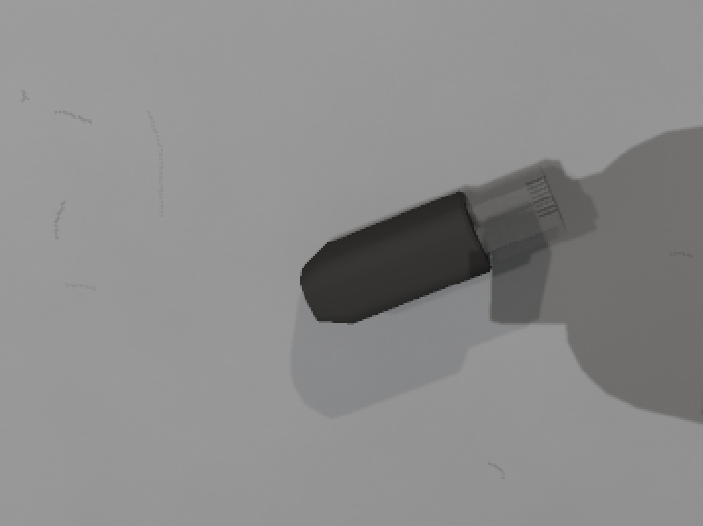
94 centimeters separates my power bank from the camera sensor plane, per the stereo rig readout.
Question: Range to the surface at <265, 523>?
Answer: Roughly 25.8 centimeters.

